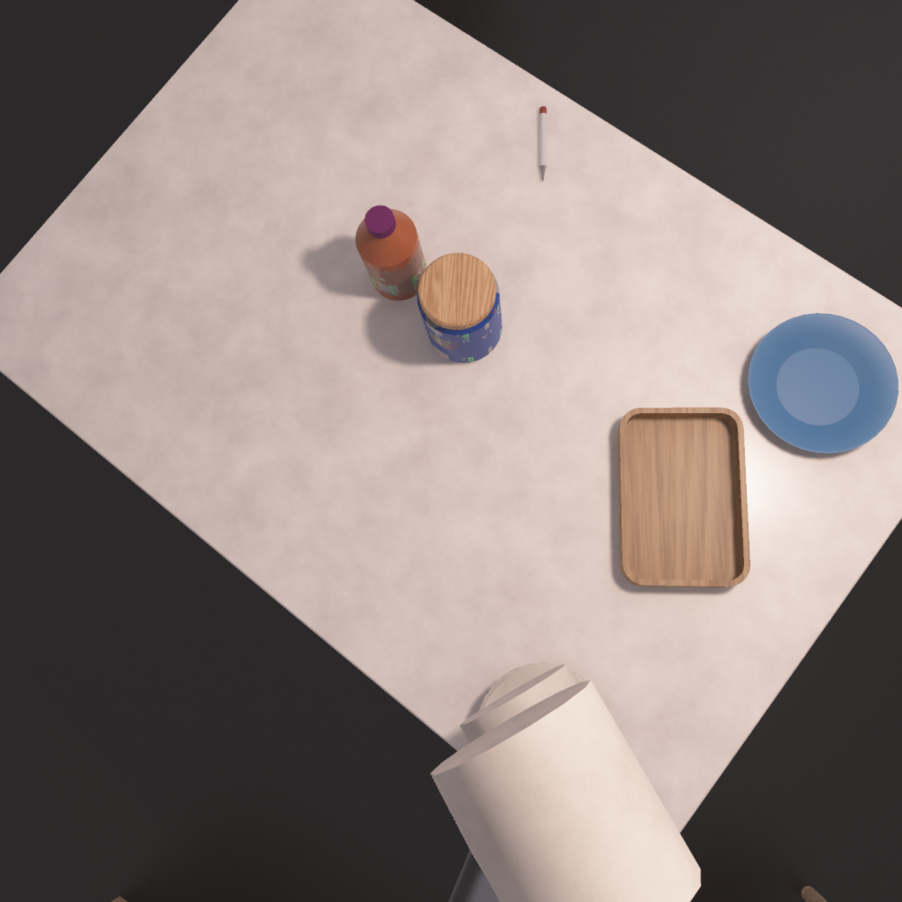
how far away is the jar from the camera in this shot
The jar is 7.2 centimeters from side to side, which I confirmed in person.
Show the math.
Physical size ≈ 7.2 cm (from the question)
Endpoints: (420, 311), (500, 304)
Size in pixels = sqrt((500 - 420)^2 + (311 - 304)^2) = 80 px
Focal length ≈ 860 px
Distance from the camera = focal length * physical size / size in pixels = 860 * 7.2 / 80 = 77.4 cm
